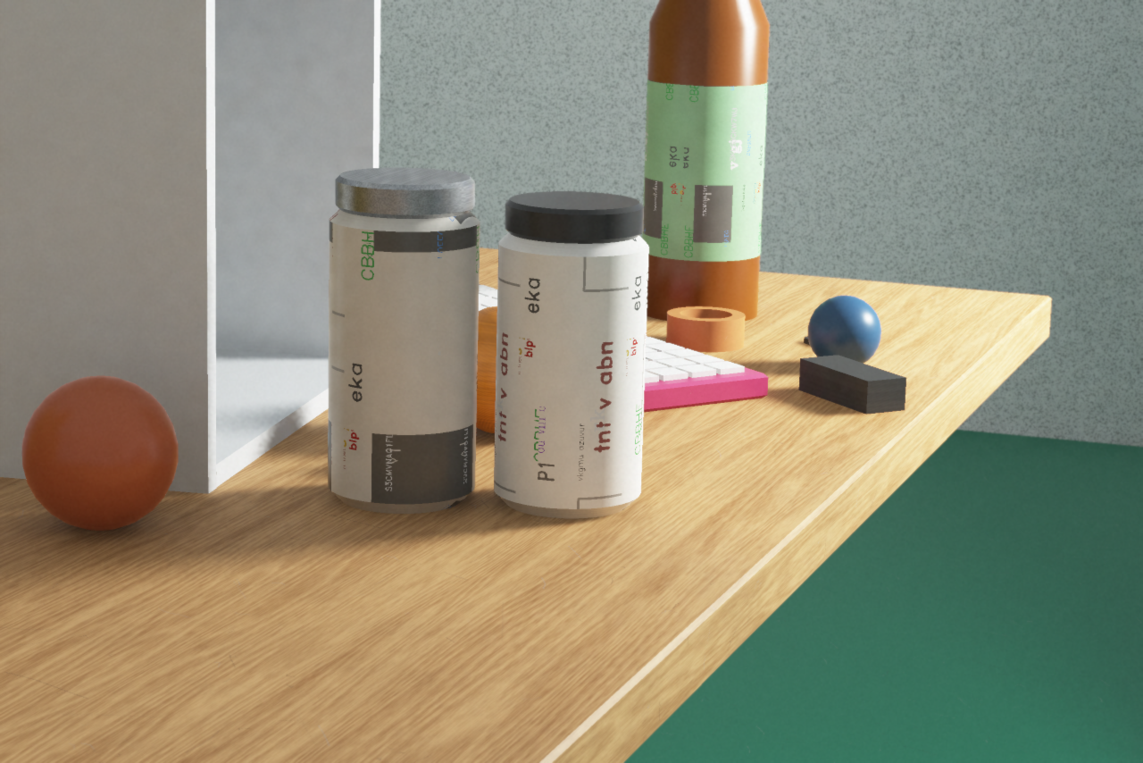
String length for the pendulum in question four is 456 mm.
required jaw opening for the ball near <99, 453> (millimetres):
65
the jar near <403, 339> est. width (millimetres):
66
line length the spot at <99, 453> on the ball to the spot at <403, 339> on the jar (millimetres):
143
